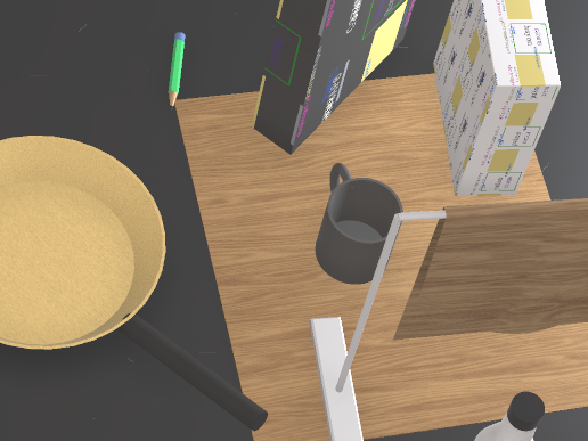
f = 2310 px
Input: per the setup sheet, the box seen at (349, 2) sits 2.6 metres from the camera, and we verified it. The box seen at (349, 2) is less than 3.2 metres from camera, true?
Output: yes
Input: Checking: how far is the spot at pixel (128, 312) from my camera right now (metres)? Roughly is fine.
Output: around 2.6 metres
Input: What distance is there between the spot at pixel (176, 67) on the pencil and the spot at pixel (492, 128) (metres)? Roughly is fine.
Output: around 0.4 metres
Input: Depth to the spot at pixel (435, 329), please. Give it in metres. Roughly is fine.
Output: around 2.6 metres
